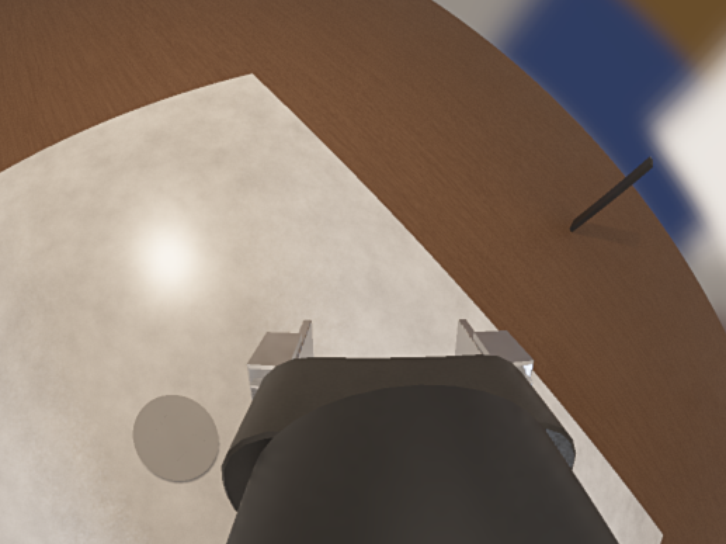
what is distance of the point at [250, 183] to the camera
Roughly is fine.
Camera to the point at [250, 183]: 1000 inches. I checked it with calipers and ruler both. It looks closer to 19 inches, so I'd double-check that 1000 inches.
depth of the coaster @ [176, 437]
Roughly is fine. 12 inches
